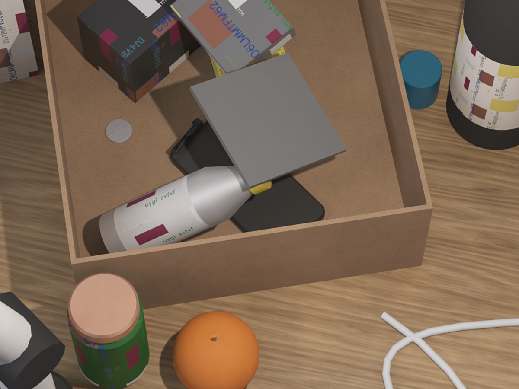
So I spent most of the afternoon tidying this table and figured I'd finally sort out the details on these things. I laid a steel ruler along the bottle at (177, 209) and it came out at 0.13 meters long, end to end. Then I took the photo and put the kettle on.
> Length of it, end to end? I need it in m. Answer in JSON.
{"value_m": 0.13}
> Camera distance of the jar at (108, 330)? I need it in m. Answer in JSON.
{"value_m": 1.43}
